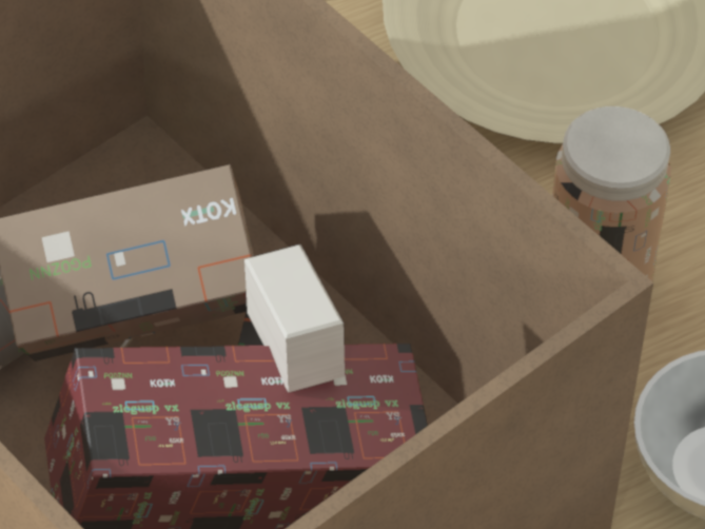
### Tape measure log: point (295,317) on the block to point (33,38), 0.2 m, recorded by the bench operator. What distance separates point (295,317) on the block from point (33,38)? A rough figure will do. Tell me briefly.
0.2 m

